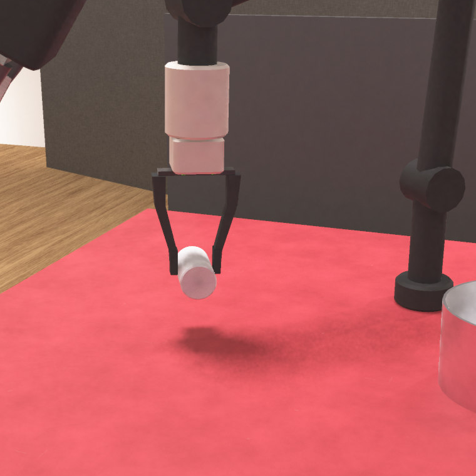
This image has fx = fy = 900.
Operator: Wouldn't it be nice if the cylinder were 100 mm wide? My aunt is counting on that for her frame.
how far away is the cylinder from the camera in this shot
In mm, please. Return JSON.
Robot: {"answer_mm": 1045}
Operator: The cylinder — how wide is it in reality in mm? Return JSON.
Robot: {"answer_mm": 41}
